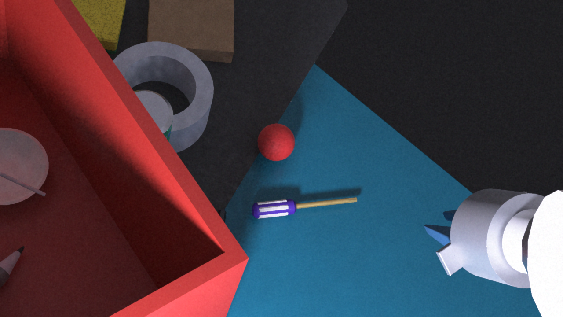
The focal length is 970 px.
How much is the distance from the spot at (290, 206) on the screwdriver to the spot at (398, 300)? 14.7 centimetres
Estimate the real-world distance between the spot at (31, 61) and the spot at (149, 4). 17.7 centimetres
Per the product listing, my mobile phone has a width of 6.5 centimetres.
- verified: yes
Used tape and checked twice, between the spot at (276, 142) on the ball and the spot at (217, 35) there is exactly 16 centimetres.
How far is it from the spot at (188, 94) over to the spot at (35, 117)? 16.8 centimetres
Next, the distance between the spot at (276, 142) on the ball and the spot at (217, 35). 16 centimetres
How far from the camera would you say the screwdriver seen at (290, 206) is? 103.5 centimetres
